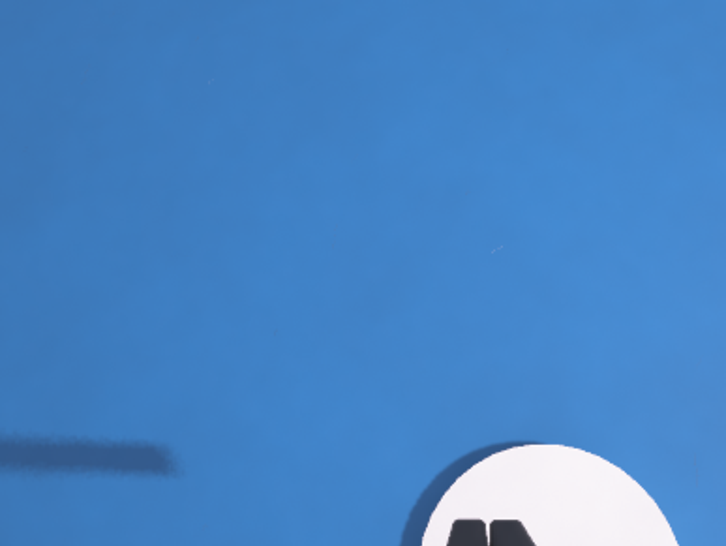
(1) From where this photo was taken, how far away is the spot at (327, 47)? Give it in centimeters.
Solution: In camera coordinates, the spot at (327, 47) has a depth of 31.1 cm.
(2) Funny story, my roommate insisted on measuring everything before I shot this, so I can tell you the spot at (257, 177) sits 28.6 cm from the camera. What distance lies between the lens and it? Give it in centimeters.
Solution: The range from the camera to the spot at (257, 177) is 28.6 cm.
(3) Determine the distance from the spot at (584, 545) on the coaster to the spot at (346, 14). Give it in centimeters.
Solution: The Euclidean distance from the spot at (584, 545) on the coaster to the spot at (346, 14) measures 29 cm.
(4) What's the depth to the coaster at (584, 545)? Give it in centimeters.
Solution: Along the camera's viewing axis, the coaster at (584, 545) is 17.6 cm out.
